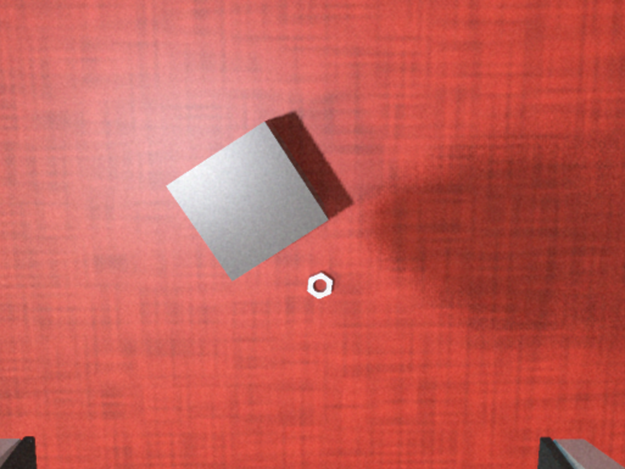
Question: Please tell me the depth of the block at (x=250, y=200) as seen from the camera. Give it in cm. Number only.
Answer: 32.1

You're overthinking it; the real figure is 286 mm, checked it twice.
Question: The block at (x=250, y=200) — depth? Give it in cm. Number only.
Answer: 28.6

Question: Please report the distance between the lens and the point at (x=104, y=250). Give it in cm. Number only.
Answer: 33.8

